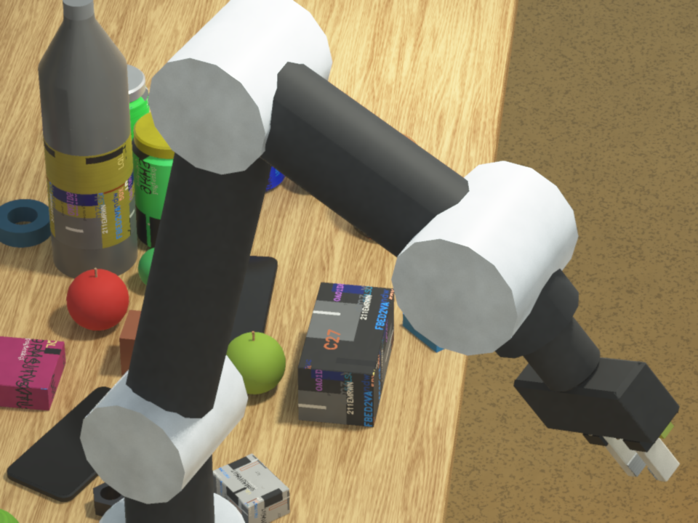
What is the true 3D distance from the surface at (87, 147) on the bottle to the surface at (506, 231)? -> 0.83 m
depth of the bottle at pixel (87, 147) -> 2.97 m
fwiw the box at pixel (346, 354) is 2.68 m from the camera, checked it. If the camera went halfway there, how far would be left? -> 1.34 m
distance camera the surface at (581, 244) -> 4.09 m
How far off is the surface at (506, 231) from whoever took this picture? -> 2.1 m
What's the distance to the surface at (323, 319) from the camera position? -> 2.72 m
